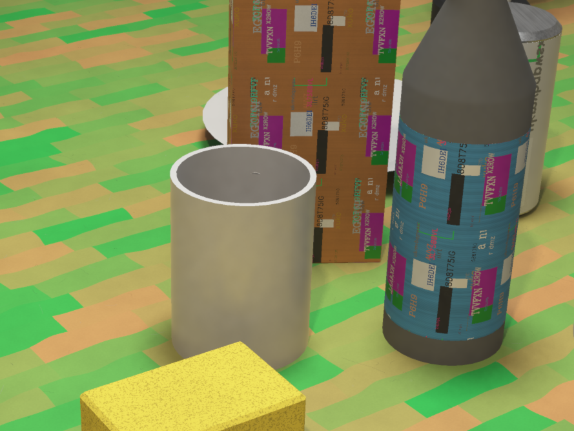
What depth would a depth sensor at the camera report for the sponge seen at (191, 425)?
About 56.6cm.

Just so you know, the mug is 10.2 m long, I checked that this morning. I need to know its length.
Roughly 10.2cm. The 10.2 m figure must have the wrong number or unit.

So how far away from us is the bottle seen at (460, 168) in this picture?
About 62.3cm.

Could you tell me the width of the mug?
About 6.9cm.

